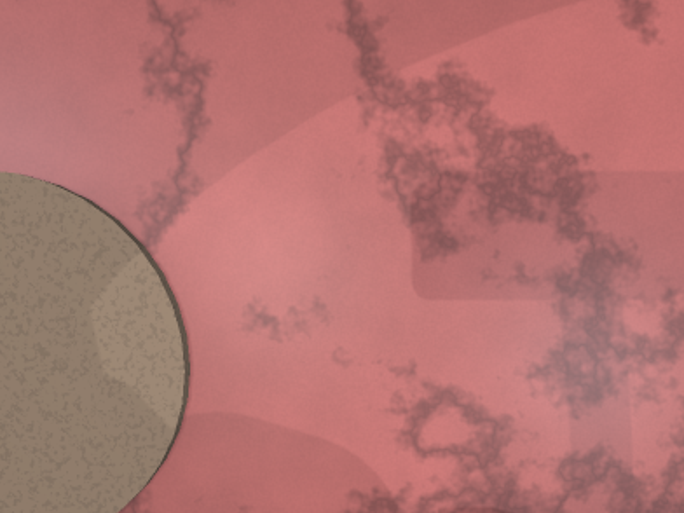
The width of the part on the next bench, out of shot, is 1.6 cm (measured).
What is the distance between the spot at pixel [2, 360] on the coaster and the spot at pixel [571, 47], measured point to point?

Approx. 17.1 cm

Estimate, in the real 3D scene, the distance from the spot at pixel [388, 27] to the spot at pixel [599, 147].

Approx. 6.3 cm

